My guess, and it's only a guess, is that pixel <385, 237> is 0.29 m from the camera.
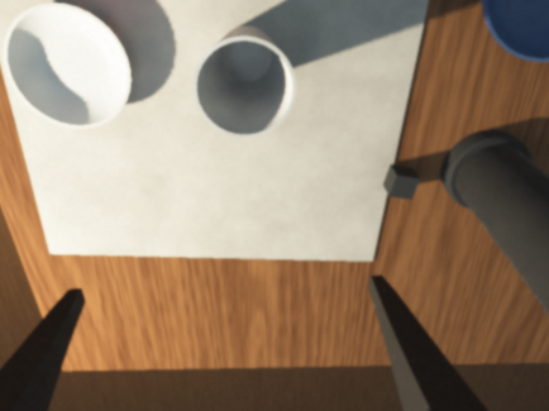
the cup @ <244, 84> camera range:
0.425 m
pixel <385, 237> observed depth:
0.548 m
